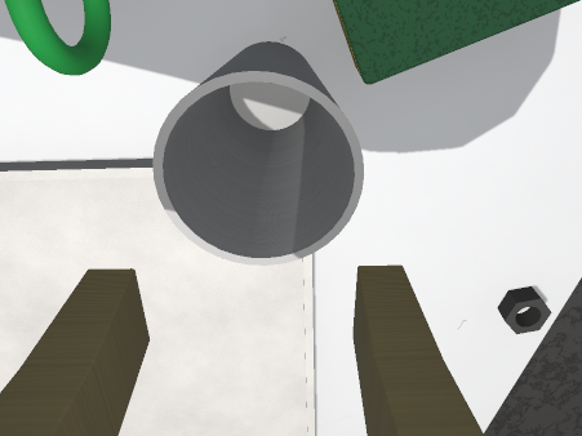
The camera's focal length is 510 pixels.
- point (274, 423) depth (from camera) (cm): 36.9
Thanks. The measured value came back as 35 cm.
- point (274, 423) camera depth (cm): 35
